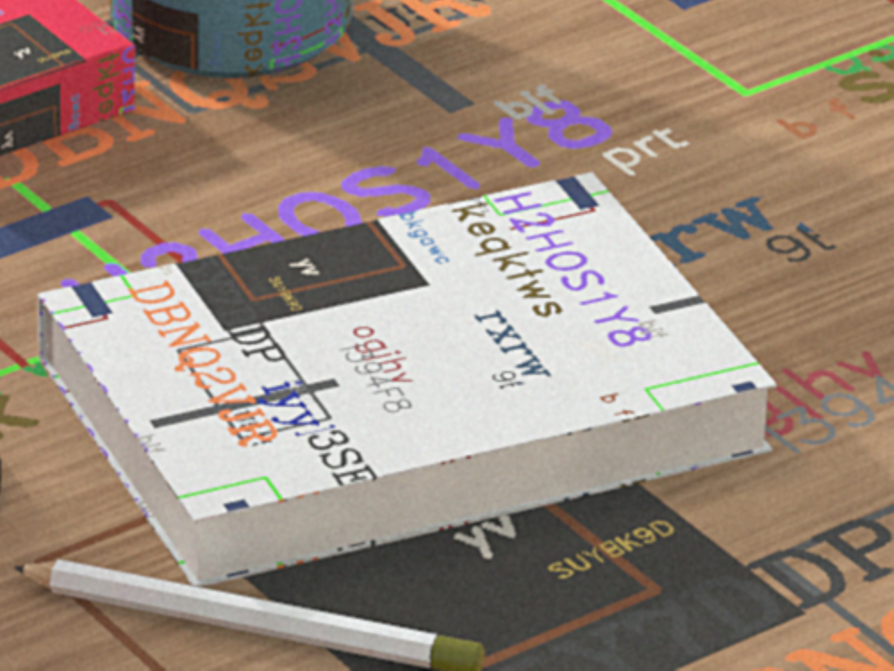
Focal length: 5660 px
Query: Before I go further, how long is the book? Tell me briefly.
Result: around 0.6 feet
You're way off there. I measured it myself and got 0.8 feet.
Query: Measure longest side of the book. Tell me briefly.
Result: Based on your figure, 0.8 feet.
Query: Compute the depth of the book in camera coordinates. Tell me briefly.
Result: 7.1 feet from the camera.
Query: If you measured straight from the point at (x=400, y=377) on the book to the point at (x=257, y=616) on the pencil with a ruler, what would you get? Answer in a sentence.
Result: It comes to 0.4 feet.
